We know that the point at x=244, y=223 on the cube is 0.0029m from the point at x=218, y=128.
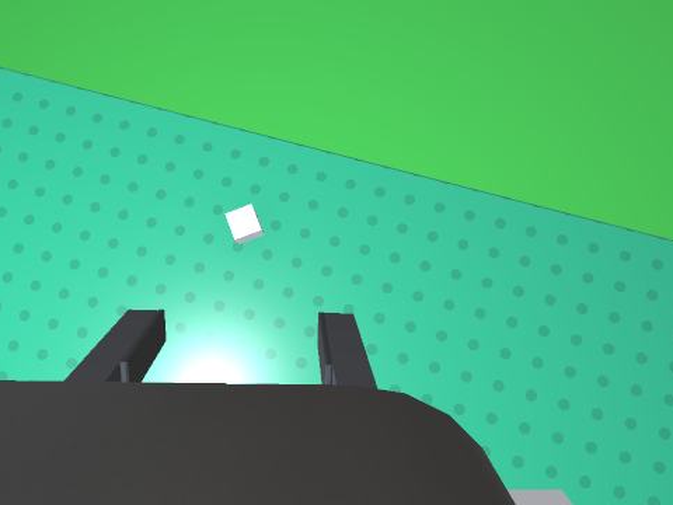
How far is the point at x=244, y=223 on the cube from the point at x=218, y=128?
Roughly 0.096m. The 0.0029m figure must have the wrong number or unit.

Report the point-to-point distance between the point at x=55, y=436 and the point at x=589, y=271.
0.407m.

